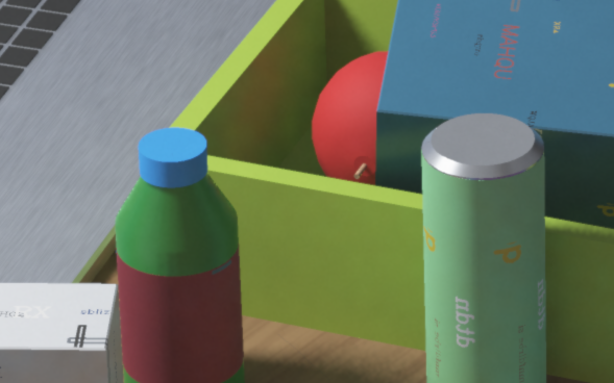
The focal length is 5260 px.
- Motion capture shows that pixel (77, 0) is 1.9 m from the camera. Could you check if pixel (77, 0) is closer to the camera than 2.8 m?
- Yes.
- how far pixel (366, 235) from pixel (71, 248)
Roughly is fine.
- 0.1 m.
